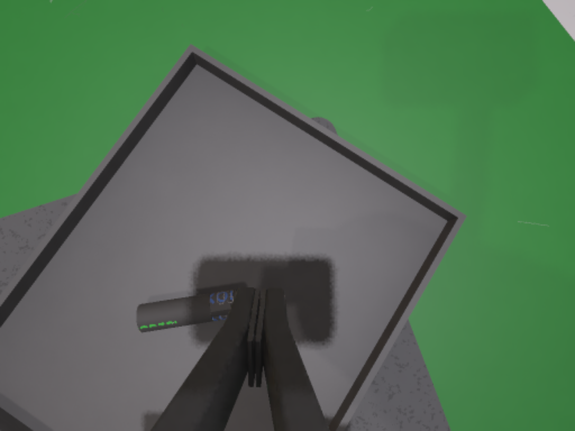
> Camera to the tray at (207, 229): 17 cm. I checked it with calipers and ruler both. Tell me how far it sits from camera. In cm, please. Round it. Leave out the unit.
17
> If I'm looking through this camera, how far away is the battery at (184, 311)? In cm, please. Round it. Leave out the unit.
15
